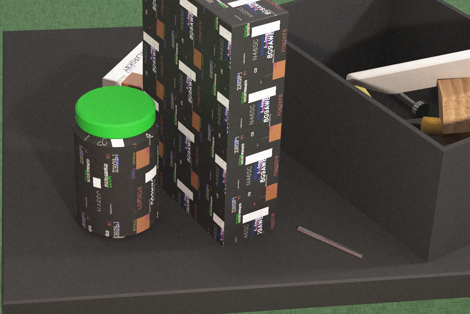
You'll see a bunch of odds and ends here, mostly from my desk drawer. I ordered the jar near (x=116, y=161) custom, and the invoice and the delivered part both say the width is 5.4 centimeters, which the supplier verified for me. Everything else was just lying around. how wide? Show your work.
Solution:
Actual size = 5.4 cm, as given
No estimate is needed, so the answer is 5.4 cm.
